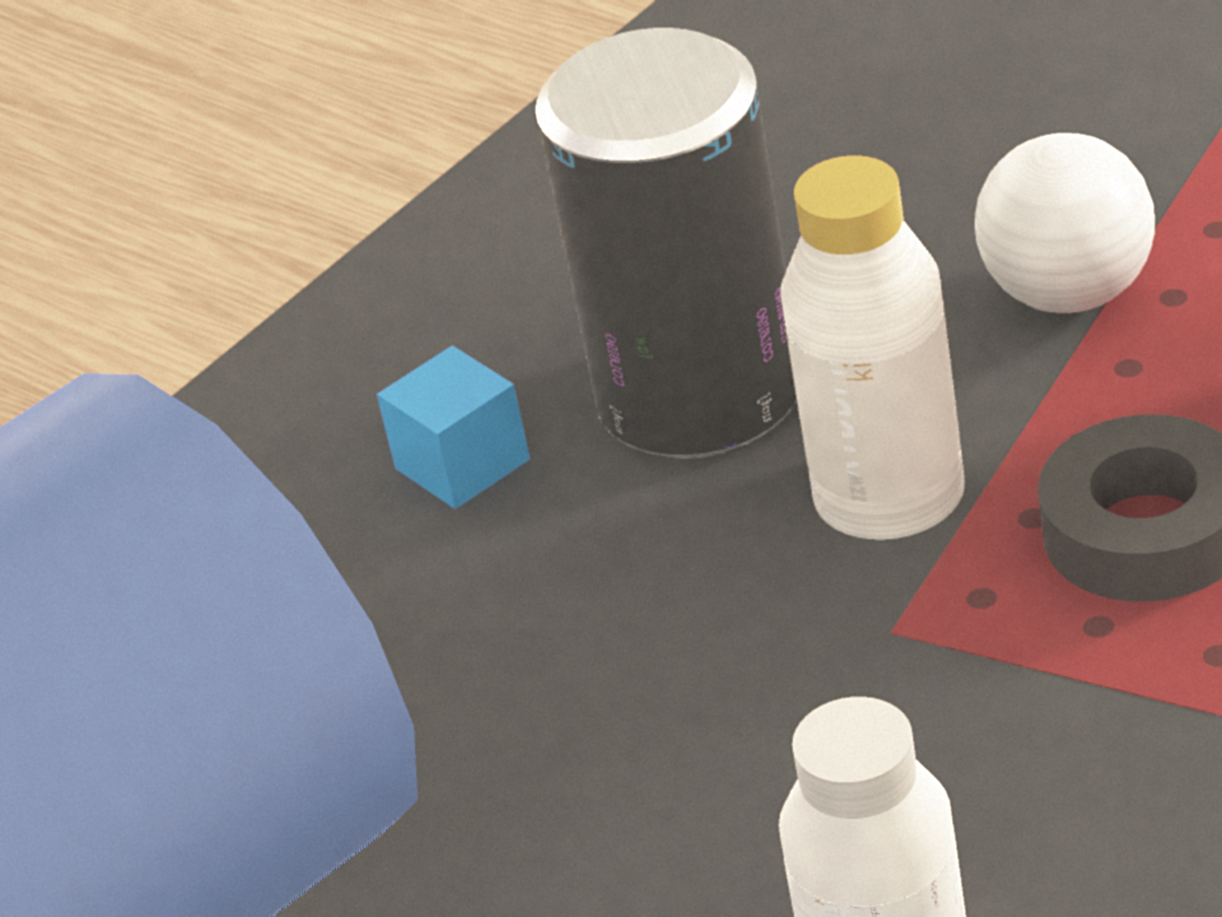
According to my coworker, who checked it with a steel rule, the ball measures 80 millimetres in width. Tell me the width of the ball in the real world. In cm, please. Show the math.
True size = 8.0 cm (as stated)
There's nothing to calculate: the width is 8.0 cm.
